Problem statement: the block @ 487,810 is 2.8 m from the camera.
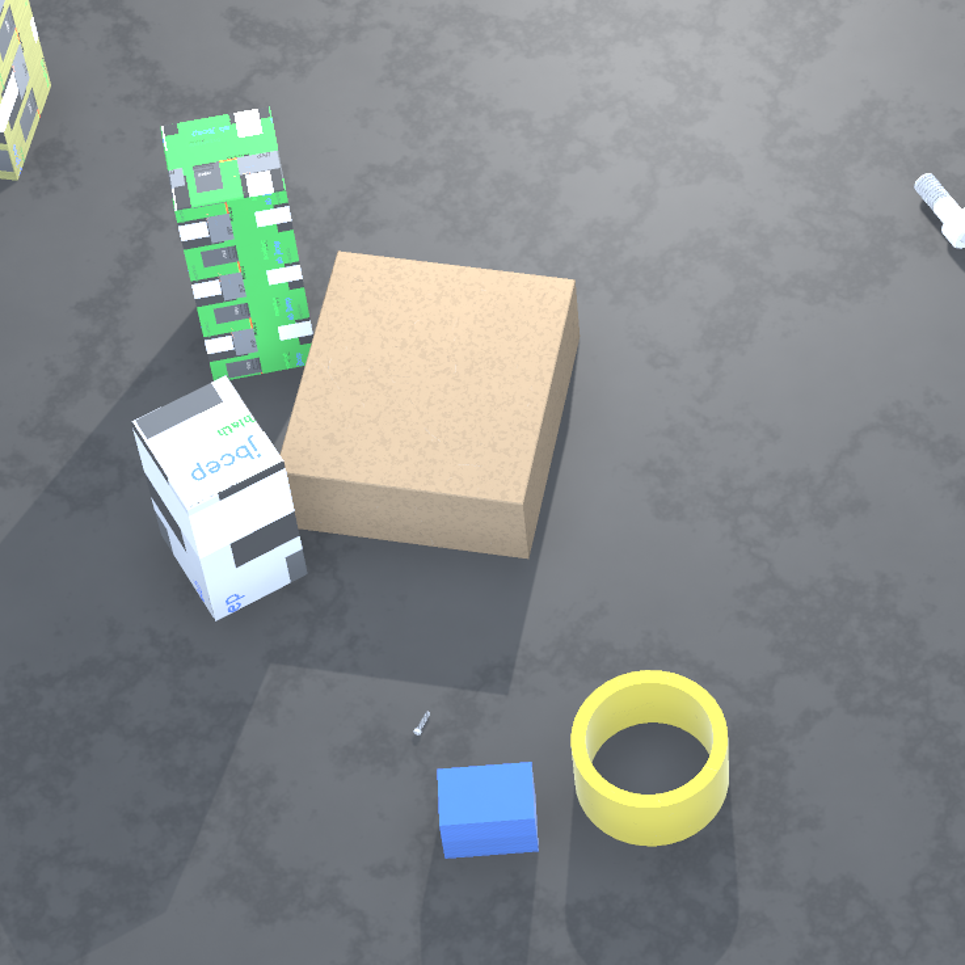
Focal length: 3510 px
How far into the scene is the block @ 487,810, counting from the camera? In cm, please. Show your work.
Distance from the camera: about 280.0 cm, as given
So the depth is 280.0 cm.
